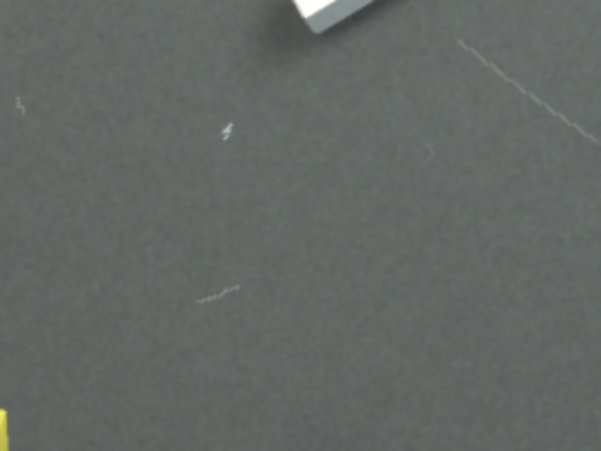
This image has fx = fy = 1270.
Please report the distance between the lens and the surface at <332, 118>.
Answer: Approximately 17.1 centimetres
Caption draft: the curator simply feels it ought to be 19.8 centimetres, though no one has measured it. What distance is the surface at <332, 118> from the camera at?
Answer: Approximately 17.1 centimetres
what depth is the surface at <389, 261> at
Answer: Approximately 17.1 centimetres
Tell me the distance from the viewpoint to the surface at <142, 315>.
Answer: Approximately 17.6 centimetres
